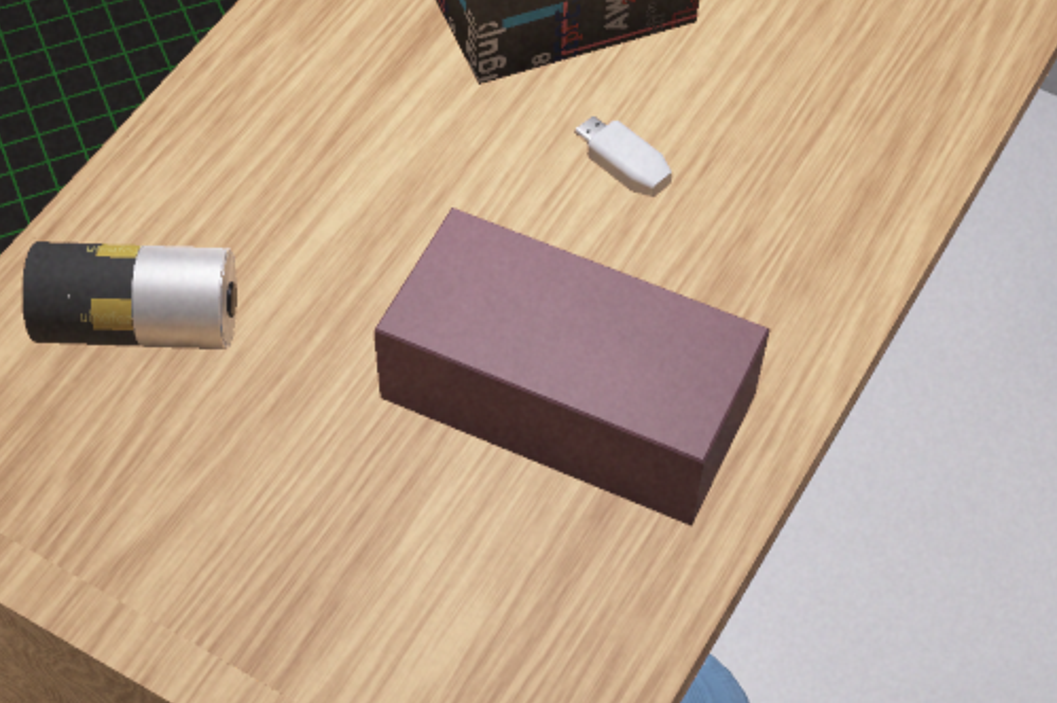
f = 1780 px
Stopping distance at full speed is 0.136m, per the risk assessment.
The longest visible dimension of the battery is 0.053m.
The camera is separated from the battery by 0.446m.
